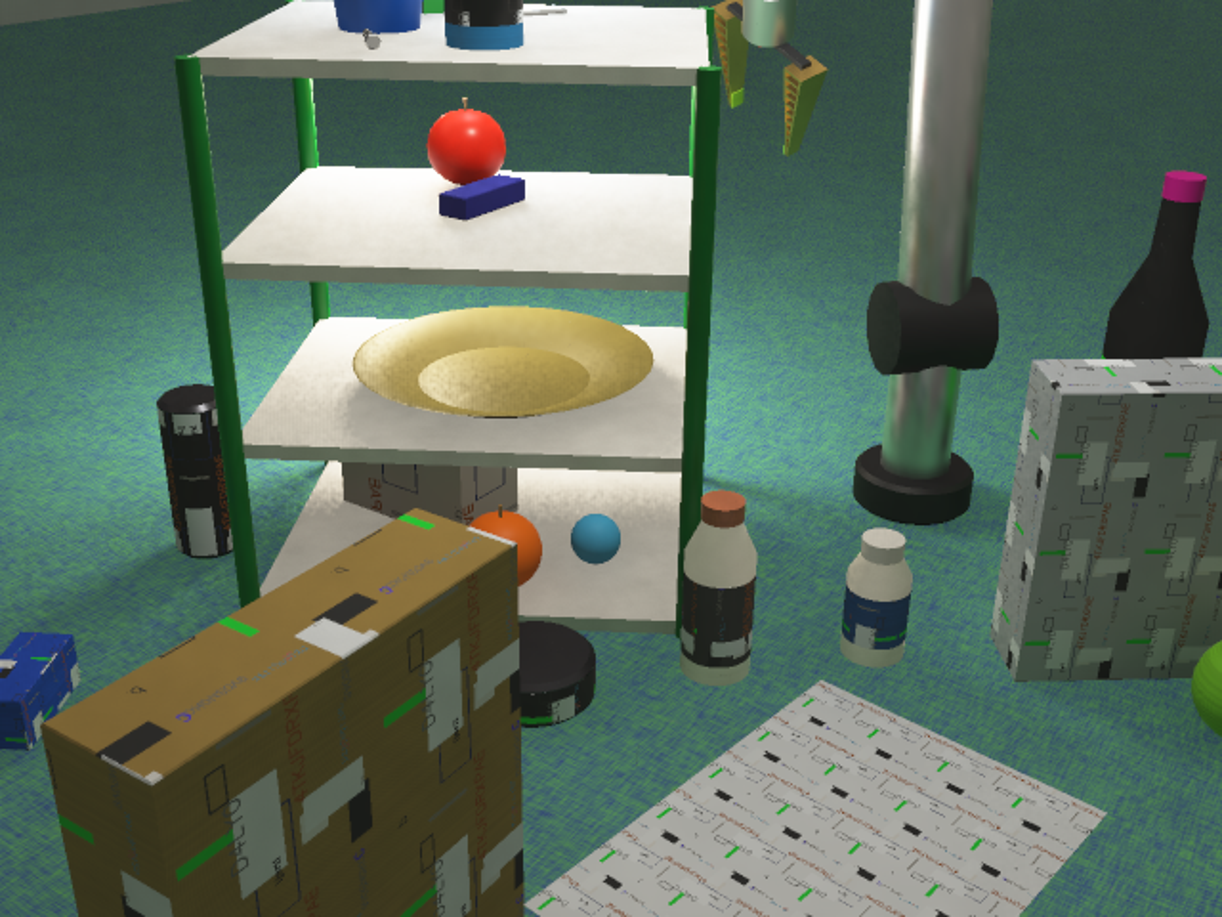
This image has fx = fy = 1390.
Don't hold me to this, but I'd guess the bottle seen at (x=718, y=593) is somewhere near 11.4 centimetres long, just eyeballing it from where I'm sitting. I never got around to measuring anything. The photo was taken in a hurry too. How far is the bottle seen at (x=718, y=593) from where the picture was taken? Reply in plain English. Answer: The depth is 93.7 centimetres.
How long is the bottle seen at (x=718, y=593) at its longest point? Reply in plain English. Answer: I'd put the bottle seen at (x=718, y=593) at 13.9 centimetres.
